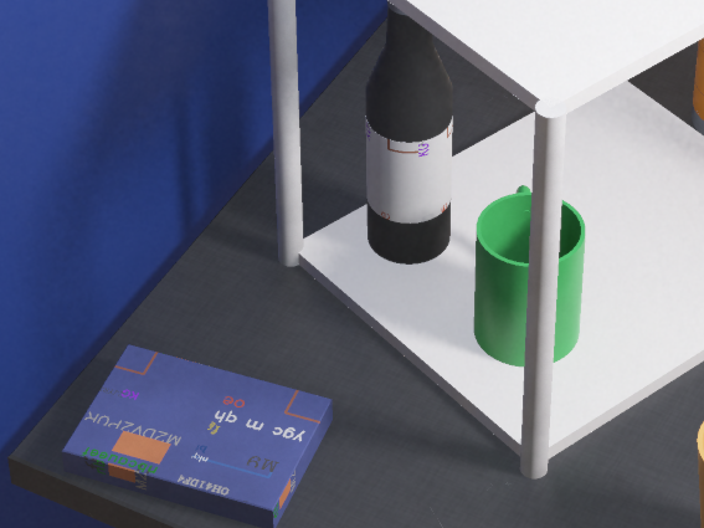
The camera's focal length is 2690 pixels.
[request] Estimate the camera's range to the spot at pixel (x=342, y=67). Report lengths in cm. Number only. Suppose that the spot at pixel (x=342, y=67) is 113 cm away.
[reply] 113
